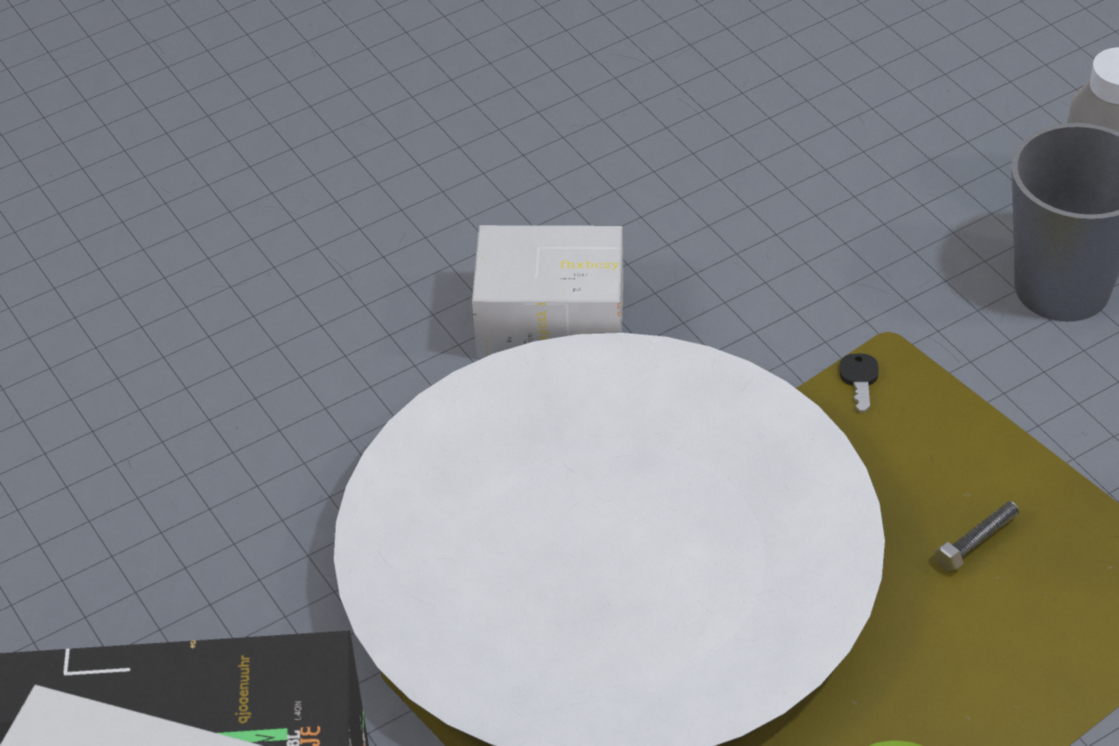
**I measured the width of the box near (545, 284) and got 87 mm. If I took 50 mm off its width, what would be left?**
37 mm.

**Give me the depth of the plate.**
Around 1305 mm.

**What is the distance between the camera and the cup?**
Around 1359 mm.

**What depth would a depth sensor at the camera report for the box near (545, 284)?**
Around 1380 mm.

